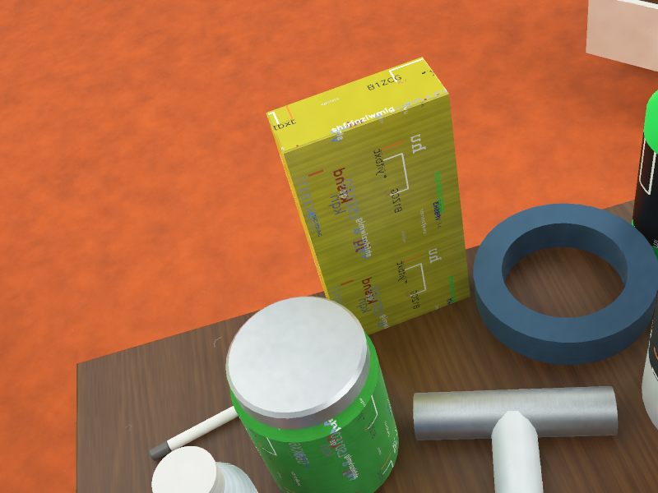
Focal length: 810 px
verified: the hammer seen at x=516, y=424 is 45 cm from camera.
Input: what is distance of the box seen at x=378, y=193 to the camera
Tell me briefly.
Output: The distance from the camera to the box seen at x=378, y=193 is 45.1 cm.
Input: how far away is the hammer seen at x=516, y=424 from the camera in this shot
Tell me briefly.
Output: Along the camera's viewing axis, the hammer seen at x=516, y=424 is 45 cm out.
